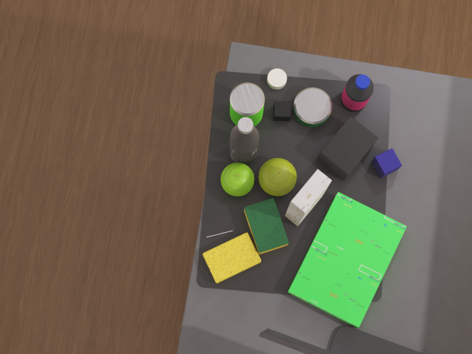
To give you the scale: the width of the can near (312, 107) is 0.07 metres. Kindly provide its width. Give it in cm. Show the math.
Physical size = 7.0 cm, as given
So the width is 7.0 cm.
